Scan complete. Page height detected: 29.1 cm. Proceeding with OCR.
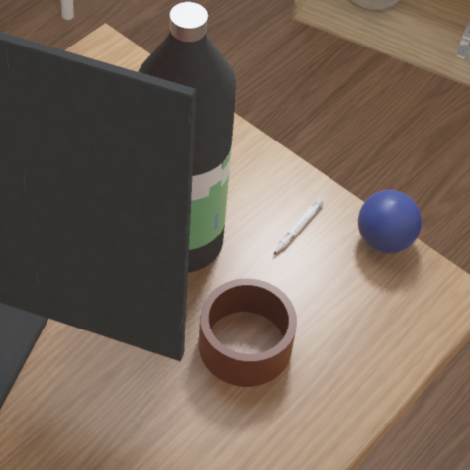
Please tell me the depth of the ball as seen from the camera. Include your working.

Actual size ≈ 6.3 cm
Endpoints: (361, 235), (416, 208)
Apparent size = √((416 - 361)² + (235 - 208)²) = 61 px
Focal length ≈ 1130 px
Depth = focal length × actual size / apparent size = 1130 × 6.3 / 61 = 116.7 cm
